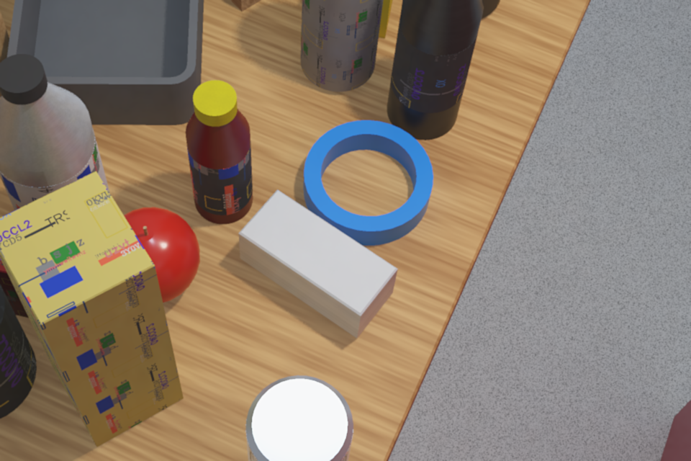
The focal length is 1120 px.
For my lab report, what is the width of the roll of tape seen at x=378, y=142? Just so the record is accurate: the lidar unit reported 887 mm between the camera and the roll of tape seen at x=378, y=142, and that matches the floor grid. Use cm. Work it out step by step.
Distance from the camera = 88.7 cm, as given
Edge pixels: (315, 143), (423, 214)
Apparent span = √((423 − 315)² + (214 − 143)²) = 129 px
Physical span = distance from the camera × apparent span / focal length = 88.7 × 129 / 1120 = 10.2 cm
